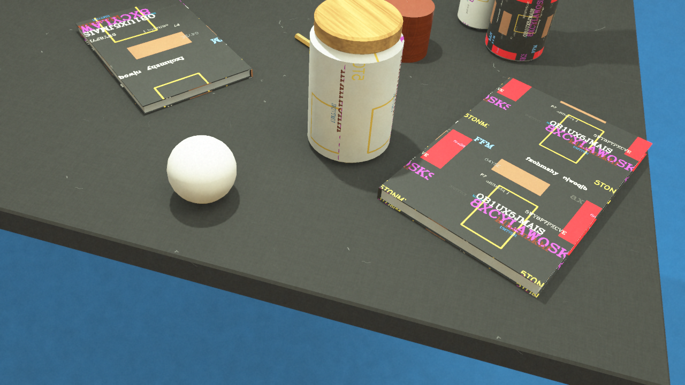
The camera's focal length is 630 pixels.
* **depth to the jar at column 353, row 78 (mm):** 505
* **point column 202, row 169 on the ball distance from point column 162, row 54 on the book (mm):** 228
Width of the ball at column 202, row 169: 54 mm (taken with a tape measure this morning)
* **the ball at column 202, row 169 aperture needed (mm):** 54
